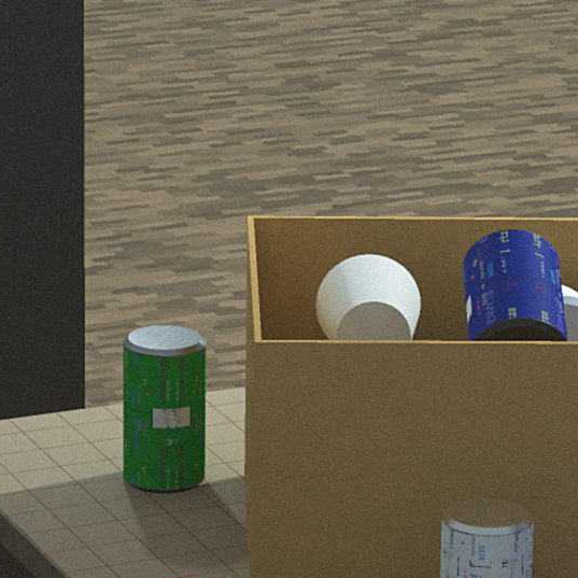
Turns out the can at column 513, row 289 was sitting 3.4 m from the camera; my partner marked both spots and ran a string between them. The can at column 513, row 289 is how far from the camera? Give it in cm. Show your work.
Depth ≈ 340.0 cm (your figure)
So the depth is 340.0 cm.
